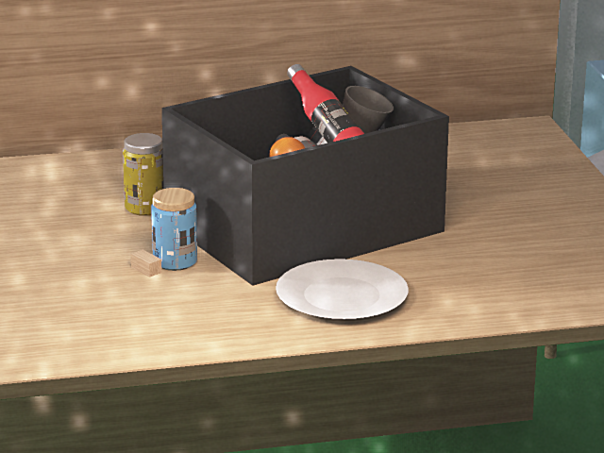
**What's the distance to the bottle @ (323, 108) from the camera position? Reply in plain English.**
Roughly 3.29 m.

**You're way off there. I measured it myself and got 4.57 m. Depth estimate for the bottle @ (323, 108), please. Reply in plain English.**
Based on your figure, 4.57 m.

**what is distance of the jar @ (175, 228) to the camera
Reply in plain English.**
It's 4.44 m away.

